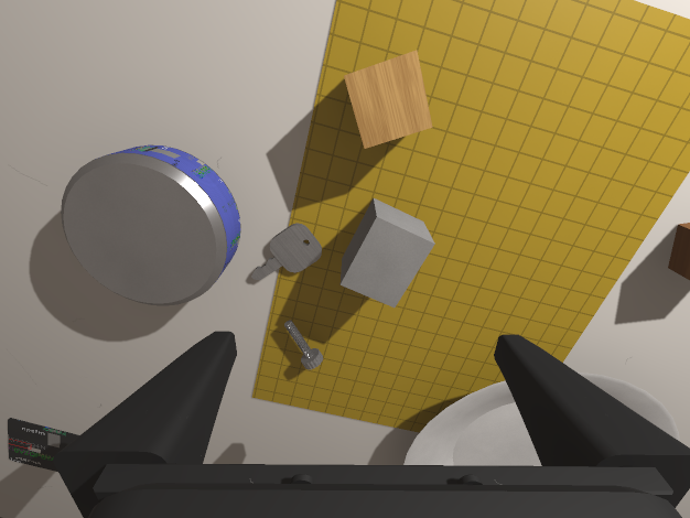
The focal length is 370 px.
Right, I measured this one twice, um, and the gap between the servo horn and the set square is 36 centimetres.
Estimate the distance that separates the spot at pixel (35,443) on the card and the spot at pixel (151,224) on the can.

26.4 centimetres

